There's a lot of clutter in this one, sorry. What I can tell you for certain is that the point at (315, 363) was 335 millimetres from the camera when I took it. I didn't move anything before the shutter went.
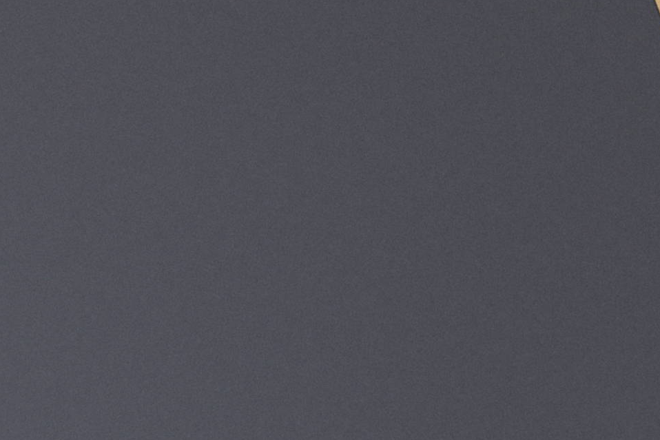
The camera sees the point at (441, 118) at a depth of 356 millimetres.
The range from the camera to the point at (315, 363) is 335 millimetres.
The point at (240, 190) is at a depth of 348 millimetres.
